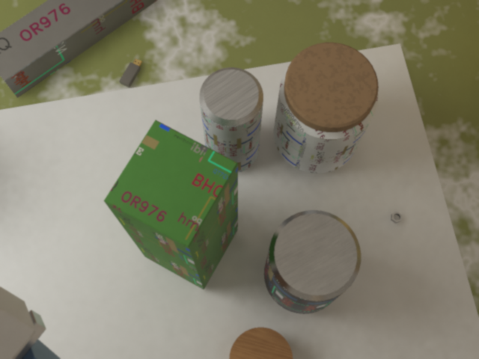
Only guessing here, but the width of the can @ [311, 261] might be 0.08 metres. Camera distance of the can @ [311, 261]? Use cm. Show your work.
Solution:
Real span: about 7.2 cm
Endpoints: (277, 228), (342, 293)
Span in pixels = sqrt((342 - 277)^2 + (293 - 228)^2) = 92 px
Focal length: about 660 px
Distance from the camera = focal length * real span / span in pixels = 660 * 7.2 / 92 = 51.7 cm
